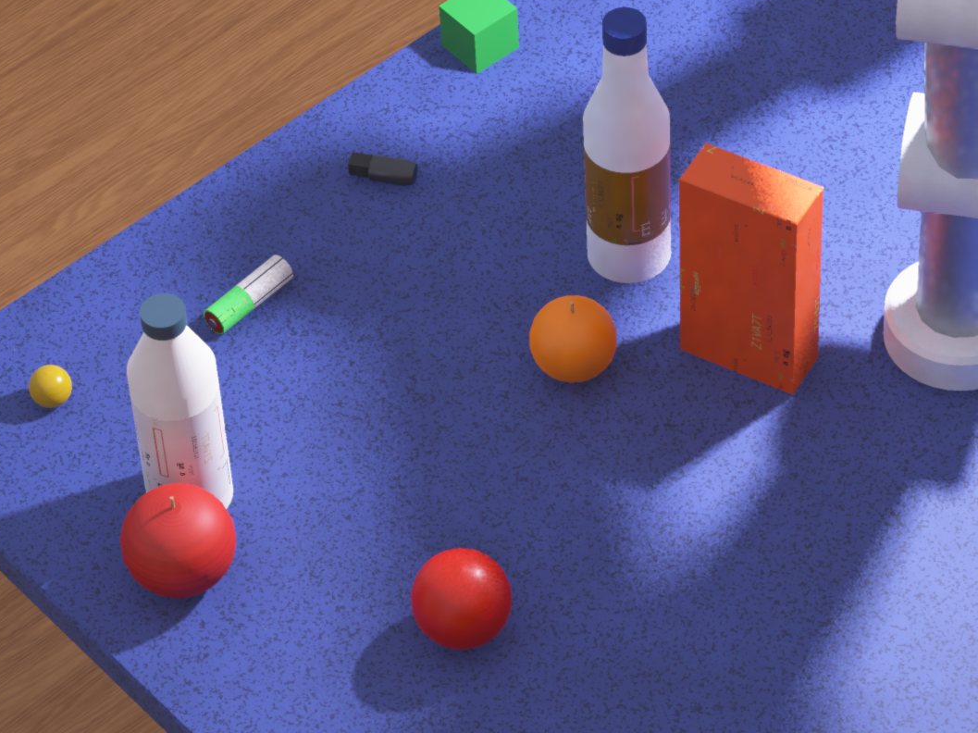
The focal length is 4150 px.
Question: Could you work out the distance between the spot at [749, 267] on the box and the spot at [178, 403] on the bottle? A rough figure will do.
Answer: 0.4 metres

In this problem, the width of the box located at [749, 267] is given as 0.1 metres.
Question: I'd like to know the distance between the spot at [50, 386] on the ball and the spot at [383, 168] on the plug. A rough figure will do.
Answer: 0.3 metres

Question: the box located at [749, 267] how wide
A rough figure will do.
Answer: 0.1 metres

